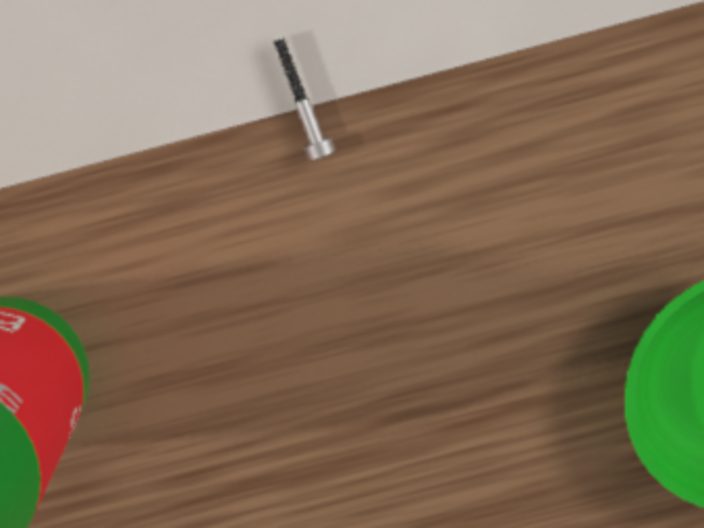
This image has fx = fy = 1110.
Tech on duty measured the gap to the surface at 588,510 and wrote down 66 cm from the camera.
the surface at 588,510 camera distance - 66 cm
